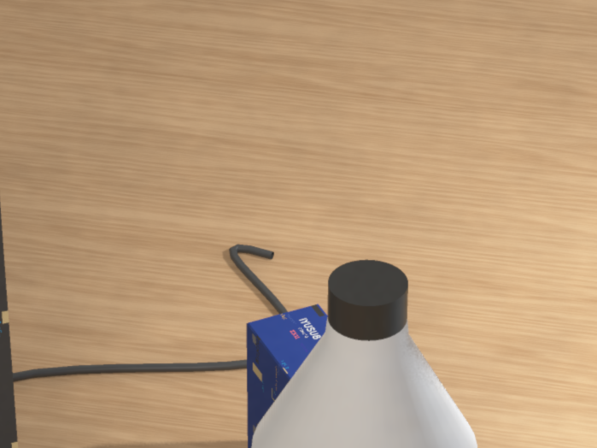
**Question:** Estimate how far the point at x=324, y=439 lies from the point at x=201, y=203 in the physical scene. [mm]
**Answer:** 608 mm

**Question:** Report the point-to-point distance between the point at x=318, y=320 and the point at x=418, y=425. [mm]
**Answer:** 350 mm

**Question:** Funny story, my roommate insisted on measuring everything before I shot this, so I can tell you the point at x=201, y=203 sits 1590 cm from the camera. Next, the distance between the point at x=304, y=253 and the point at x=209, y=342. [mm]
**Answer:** 102 mm

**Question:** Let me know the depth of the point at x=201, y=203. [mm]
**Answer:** 1590 cm can't be right. It looks like about 1590 mm.

